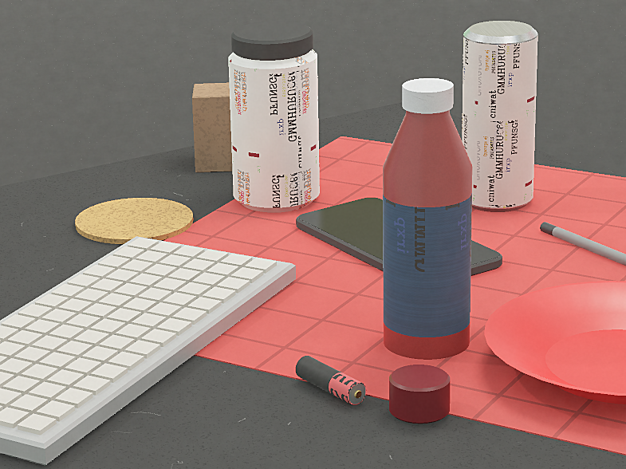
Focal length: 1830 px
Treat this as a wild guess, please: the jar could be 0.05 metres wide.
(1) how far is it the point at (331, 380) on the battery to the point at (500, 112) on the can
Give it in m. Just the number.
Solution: 0.337
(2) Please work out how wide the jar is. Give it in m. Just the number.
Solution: 0.065
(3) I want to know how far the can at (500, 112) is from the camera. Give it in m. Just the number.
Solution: 1.329
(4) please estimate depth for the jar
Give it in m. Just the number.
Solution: 1.354
